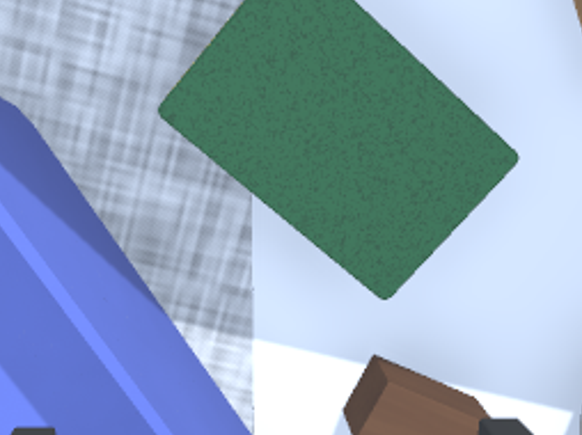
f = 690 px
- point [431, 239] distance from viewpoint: 0.25 m
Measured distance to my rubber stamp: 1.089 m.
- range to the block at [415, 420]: 0.279 m
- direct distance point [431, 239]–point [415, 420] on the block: 0.079 m
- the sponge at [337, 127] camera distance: 0.236 m
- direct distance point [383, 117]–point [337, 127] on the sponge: 0.016 m
